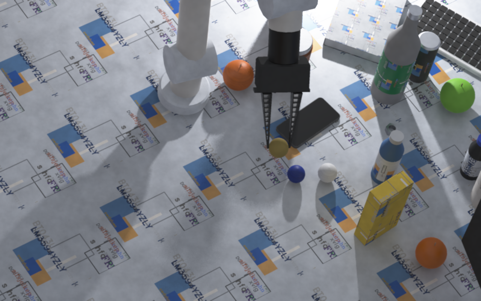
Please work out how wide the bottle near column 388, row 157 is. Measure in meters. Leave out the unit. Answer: 0.05
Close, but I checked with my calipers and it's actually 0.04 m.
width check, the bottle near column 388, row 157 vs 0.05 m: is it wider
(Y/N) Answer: N
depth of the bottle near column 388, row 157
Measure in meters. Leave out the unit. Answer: 3.27
